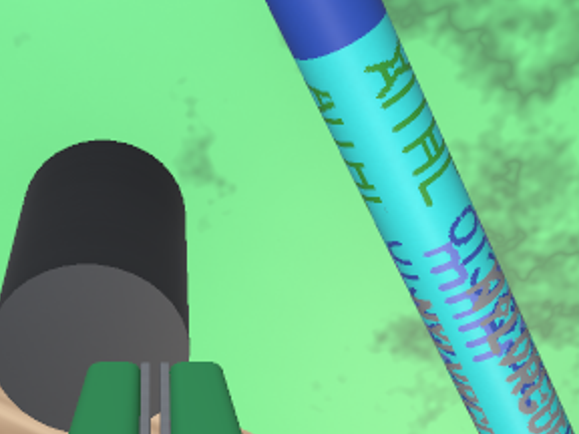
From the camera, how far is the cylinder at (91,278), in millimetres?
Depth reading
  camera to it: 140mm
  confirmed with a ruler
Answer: 140mm.
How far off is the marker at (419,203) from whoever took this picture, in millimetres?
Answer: 169mm.
